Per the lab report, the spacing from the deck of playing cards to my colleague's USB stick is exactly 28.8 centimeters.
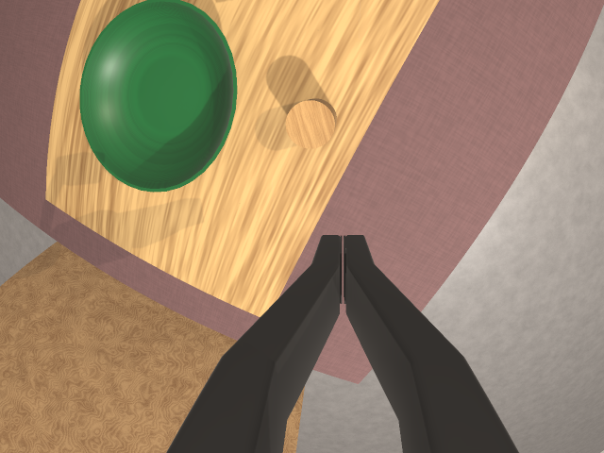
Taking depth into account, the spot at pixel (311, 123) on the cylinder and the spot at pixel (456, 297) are 111.1 centimeters apart.
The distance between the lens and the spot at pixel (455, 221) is 27 centimeters.
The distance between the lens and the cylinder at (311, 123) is 21.6 centimeters.
